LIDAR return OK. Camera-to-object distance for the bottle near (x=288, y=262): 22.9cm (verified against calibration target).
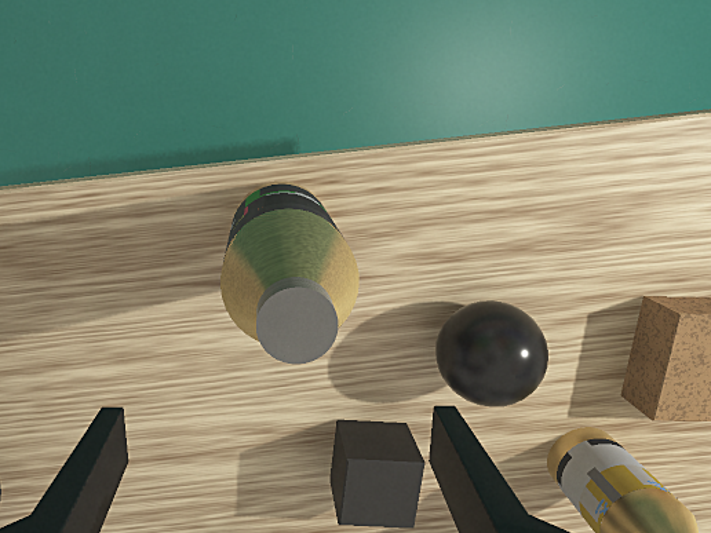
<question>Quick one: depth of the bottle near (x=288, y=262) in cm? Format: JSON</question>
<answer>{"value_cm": 22.9}</answer>
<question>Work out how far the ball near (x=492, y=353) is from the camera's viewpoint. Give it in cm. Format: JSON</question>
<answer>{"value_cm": 34.9}</answer>
